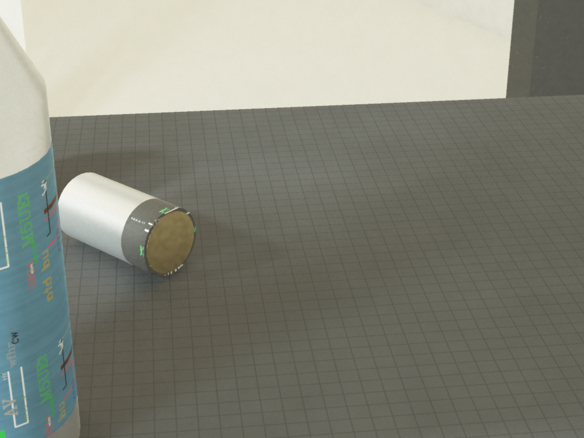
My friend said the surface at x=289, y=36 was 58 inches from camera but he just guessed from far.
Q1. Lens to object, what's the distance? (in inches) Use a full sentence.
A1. The surface at x=289, y=36 sits 135.6 inches from the camera.

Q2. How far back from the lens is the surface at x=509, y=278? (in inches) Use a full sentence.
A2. The z-distance from the camera to the surface at x=509, y=278 is 20.7 inches.

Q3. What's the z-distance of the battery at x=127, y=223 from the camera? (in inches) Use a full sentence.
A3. The battery at x=127, y=223 is at a depth of 20.3 inches.

